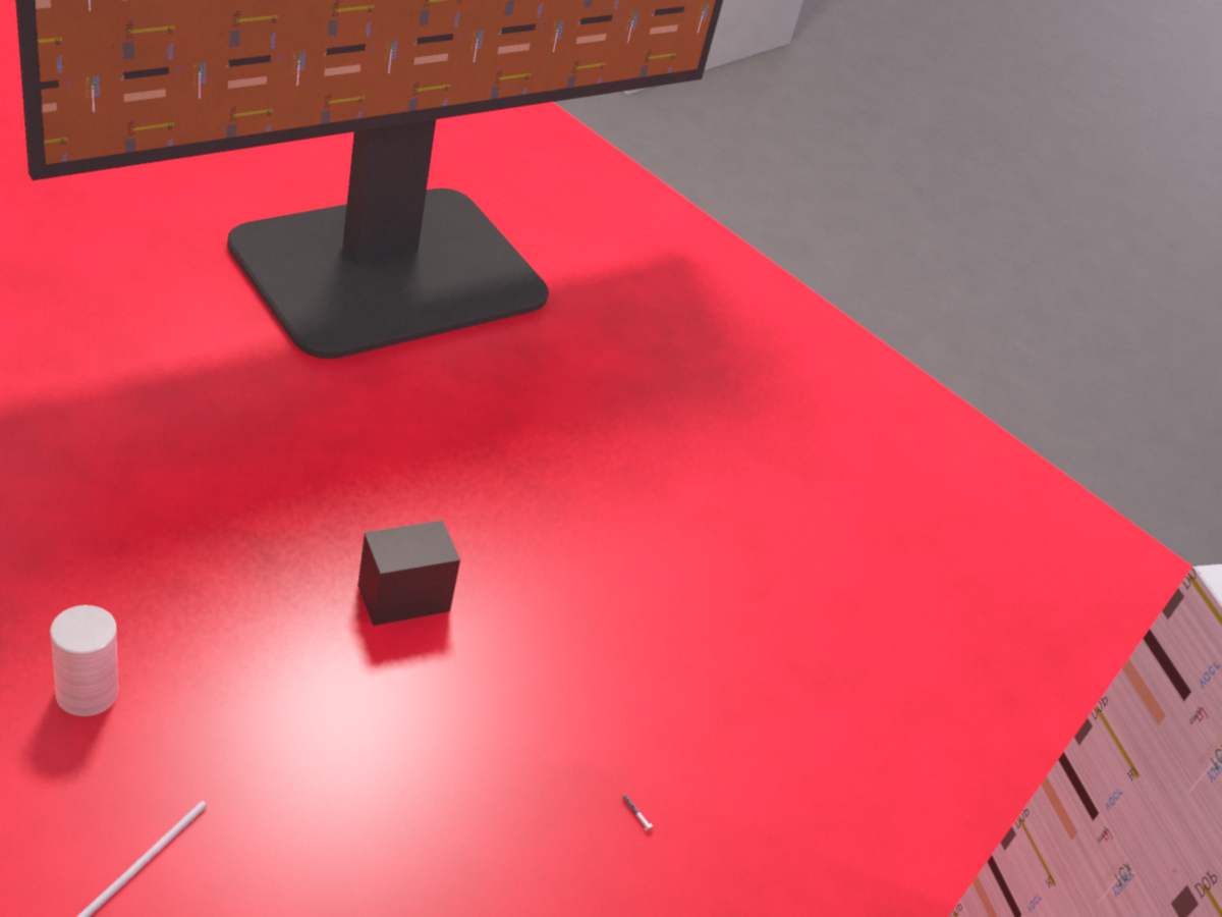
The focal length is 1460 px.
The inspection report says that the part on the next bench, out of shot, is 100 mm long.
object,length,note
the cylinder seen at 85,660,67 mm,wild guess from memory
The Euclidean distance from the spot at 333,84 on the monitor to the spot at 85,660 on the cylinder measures 444 mm.
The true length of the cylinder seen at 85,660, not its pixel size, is 64 mm.
